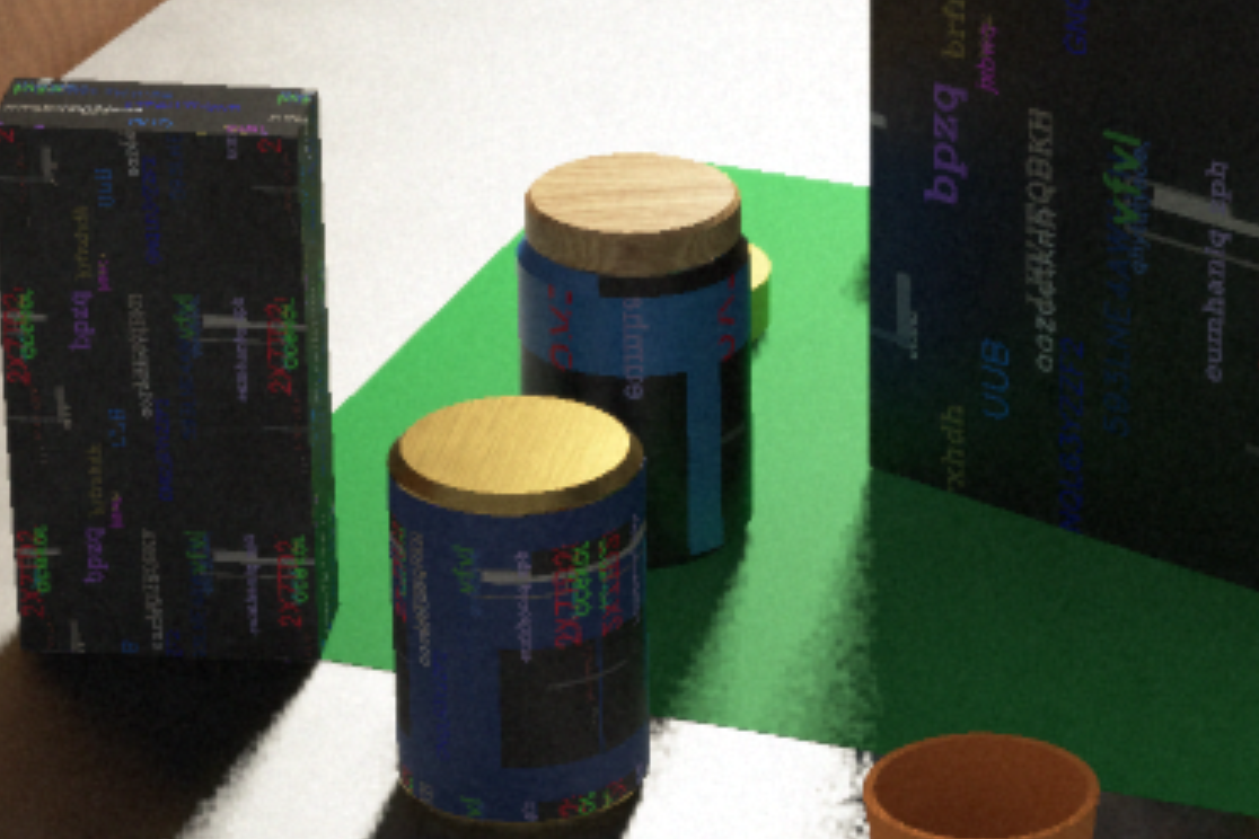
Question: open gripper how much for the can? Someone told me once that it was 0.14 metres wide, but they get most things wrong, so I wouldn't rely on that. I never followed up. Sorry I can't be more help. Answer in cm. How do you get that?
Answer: Distance ≈ 203.0 cm
Edges: (395, 618), (645, 609)
Size in pixels = √((645 − 395)² + (618 − 609)²) = 250 px
Focal length ≈ 6990 px
Physical size = distance × size in pixels / focal length = 203.0 × 250 / 6990 = 7.3 cm
